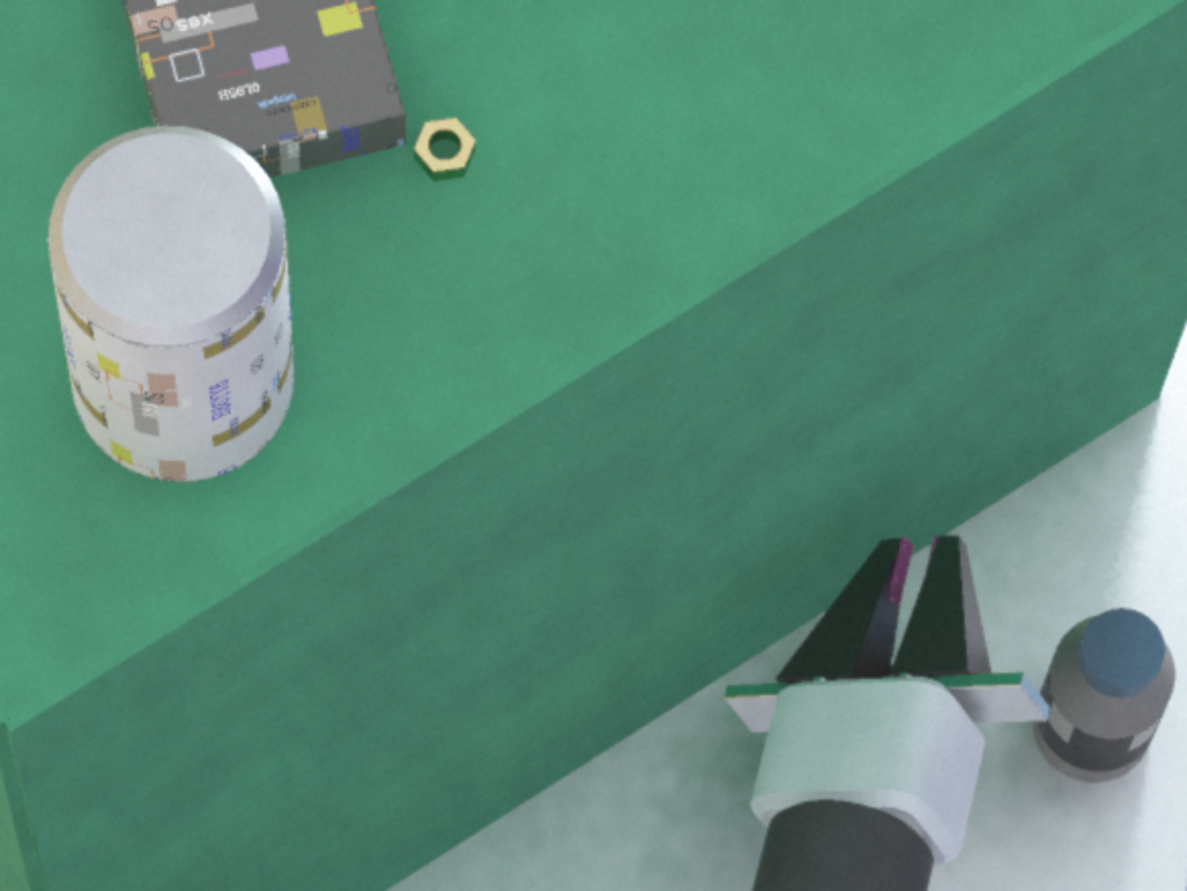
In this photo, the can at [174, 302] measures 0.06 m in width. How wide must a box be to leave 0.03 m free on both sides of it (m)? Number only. 0.12
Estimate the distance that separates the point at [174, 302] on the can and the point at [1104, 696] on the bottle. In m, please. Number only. 0.54
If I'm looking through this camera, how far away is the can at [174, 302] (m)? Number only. 1.44
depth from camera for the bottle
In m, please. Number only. 1.87
